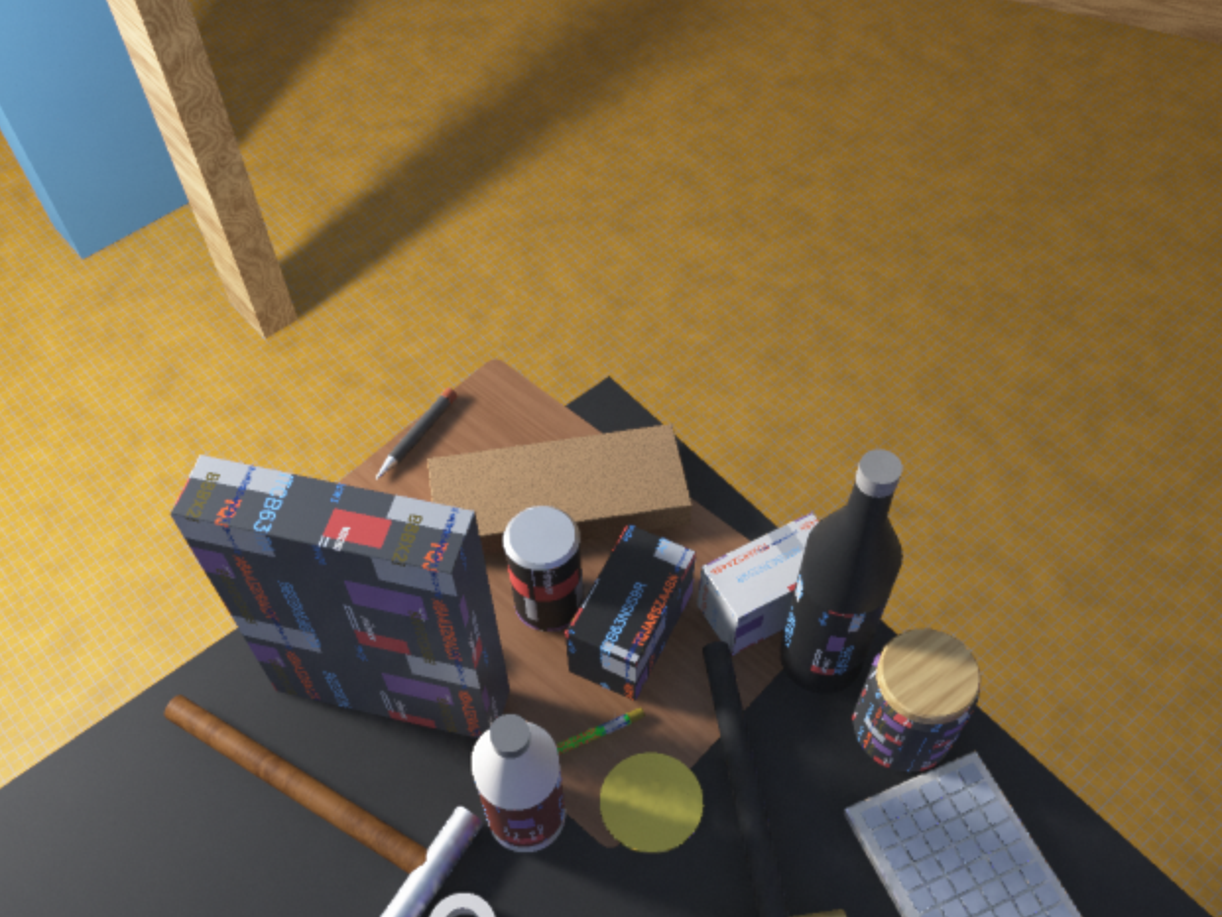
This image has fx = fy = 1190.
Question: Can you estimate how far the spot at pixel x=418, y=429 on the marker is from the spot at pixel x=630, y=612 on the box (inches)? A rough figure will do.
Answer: About 13 inches apart.

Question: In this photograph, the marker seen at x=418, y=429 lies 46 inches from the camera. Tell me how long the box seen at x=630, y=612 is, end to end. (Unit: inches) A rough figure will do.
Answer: 5 inches end to end.

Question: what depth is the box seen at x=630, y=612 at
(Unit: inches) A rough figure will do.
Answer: The camera is 39 inches from the box seen at x=630, y=612.

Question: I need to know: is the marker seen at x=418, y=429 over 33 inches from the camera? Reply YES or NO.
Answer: YES

